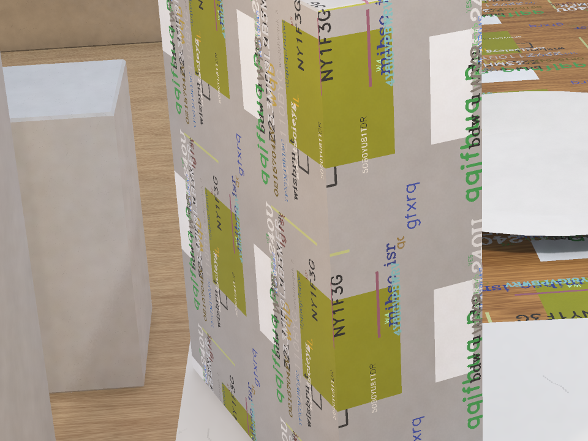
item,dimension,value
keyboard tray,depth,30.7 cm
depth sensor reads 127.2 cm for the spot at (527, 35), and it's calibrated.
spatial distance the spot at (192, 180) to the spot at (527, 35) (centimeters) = 67.3
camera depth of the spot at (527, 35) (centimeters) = 127.2
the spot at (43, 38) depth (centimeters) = 357.9
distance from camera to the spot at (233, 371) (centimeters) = 67.3
